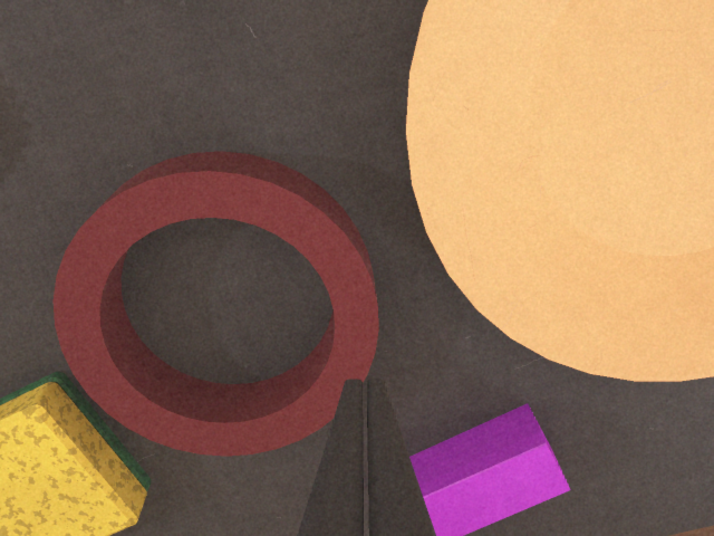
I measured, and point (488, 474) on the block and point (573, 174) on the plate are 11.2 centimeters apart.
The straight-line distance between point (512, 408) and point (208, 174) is 15.1 centimeters.
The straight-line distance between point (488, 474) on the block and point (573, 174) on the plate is 11.2 centimeters.
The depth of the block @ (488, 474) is 24.6 centimeters.
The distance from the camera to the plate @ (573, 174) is 22.3 centimeters.
